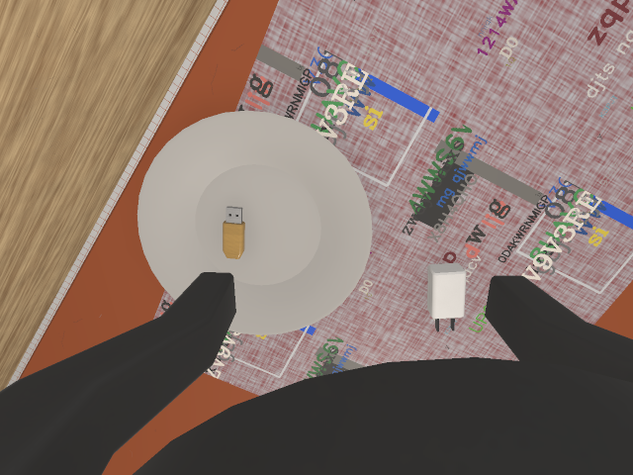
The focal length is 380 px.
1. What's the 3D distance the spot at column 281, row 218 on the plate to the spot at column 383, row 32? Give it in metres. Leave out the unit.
0.15
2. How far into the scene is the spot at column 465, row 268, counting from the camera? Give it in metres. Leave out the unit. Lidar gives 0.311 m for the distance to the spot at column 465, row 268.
0.311
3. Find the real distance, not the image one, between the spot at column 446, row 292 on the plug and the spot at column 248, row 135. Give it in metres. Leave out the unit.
0.192
